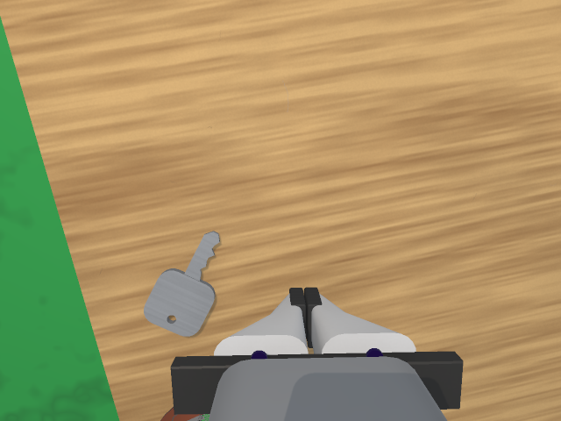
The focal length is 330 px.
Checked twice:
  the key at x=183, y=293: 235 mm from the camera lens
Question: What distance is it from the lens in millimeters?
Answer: 235mm

